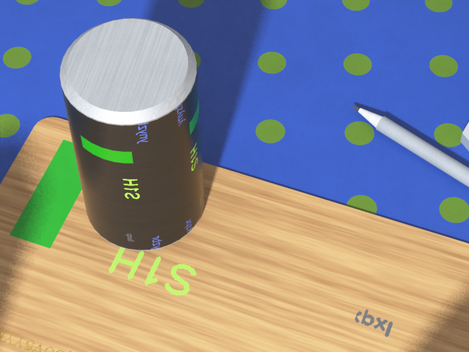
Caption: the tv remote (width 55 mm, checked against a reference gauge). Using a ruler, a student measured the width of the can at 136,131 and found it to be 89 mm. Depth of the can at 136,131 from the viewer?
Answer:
807 mm
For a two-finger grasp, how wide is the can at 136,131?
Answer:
89 mm
